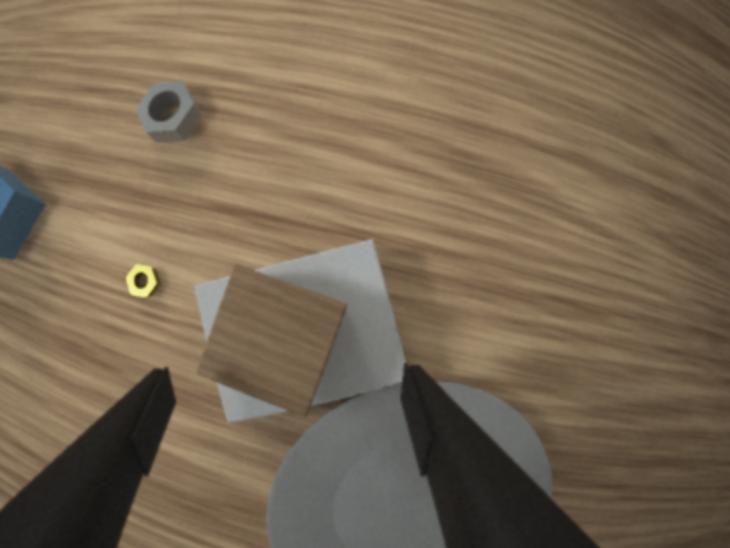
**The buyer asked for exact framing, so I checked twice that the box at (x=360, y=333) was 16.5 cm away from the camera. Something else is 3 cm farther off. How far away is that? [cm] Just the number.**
19.5

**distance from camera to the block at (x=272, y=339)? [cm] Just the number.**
12.6

